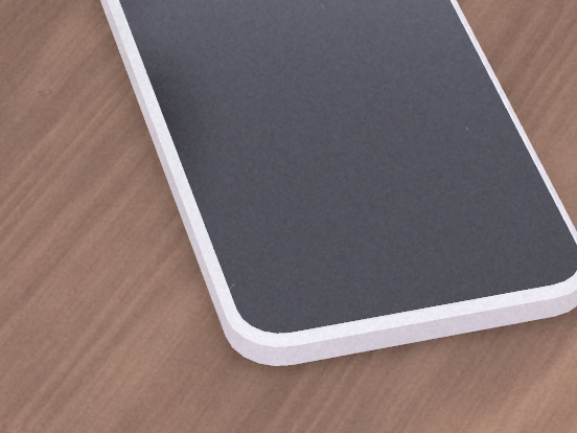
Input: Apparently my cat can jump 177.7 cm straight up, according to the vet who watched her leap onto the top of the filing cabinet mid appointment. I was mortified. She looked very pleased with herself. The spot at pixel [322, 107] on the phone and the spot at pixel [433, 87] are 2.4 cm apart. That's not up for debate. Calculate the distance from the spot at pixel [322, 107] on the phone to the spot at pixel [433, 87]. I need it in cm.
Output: 2.4 centimeters
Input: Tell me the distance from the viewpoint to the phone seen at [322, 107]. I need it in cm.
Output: 57.3 centimeters
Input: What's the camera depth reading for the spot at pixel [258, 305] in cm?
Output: 53.1 centimeters
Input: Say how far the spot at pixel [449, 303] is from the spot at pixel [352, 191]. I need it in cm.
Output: 3.5 centimeters
